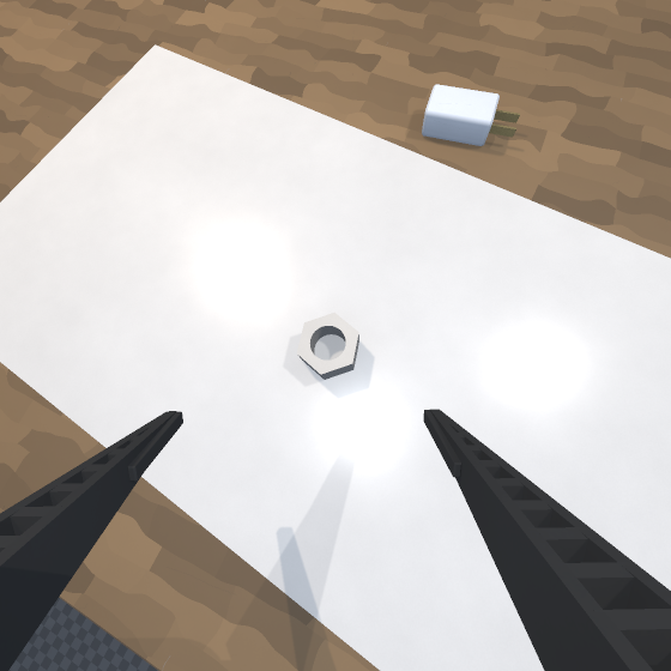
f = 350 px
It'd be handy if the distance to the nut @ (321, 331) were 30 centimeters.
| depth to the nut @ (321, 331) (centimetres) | 20.9 |
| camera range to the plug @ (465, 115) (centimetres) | 23.3 |
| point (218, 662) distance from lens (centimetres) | 17.4 |
